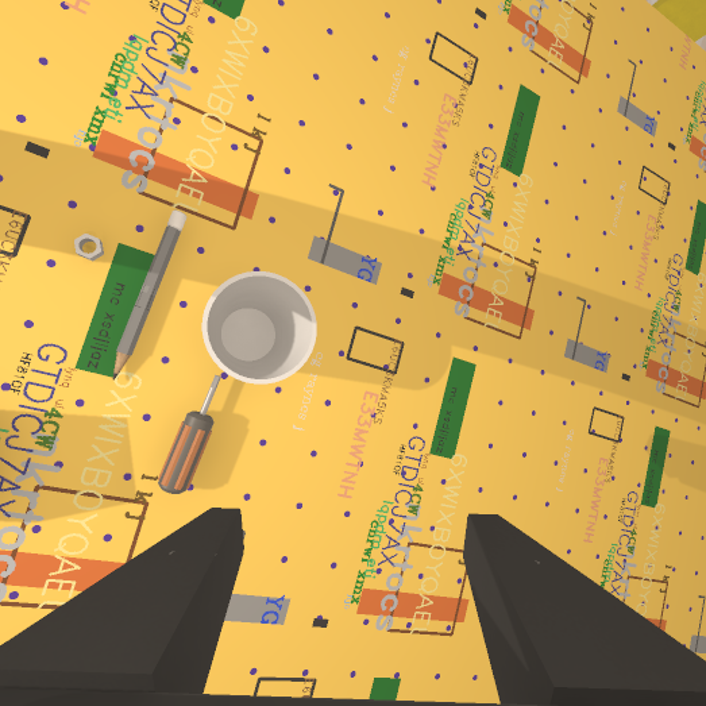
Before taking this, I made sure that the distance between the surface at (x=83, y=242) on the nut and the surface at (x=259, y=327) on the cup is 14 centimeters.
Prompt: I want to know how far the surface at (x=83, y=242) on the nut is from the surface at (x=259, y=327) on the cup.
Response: Straight line: 14 centimeters.

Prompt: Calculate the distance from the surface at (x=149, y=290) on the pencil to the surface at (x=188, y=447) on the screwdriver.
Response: It comes to 12.1 centimeters.

